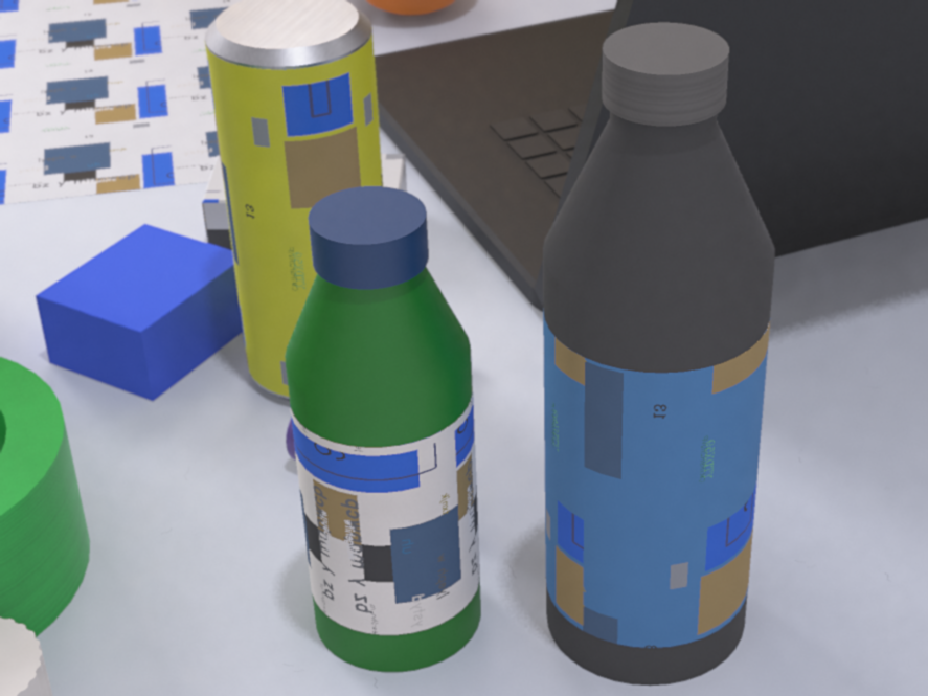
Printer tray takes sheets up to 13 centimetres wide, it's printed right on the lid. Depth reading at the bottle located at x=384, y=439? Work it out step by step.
Physical size ≈ 4.8 cm
Edges: (294, 438), (473, 420)
Size in pixels = √((473 - 294)² + (438 - 420)²) = 180 px
Focal length ≈ 1710 px
Distance from the camera = focal length × physical size / size in pixels = 1710 × 4.8 / 180 = 45.6 cm
